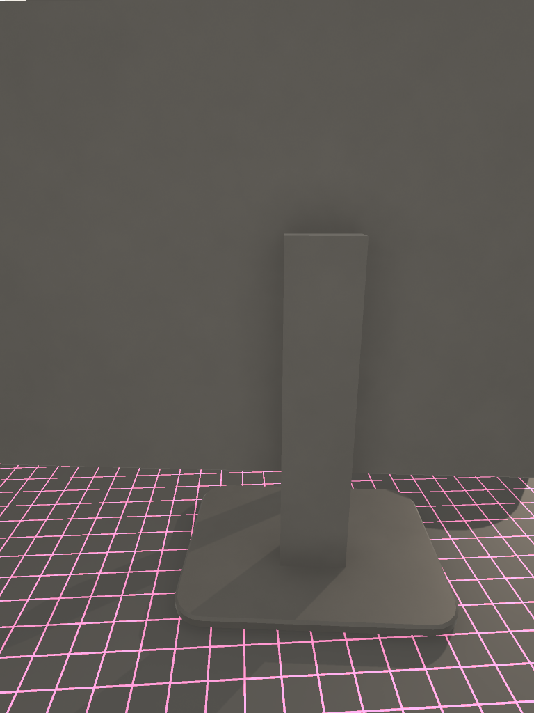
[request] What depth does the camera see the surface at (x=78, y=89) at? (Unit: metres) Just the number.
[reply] 0.3
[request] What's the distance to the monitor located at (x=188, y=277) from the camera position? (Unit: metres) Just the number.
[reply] 0.337
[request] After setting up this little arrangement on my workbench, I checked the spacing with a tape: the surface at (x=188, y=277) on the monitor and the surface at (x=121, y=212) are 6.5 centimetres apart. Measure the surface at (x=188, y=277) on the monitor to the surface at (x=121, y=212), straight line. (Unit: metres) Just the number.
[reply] 0.065
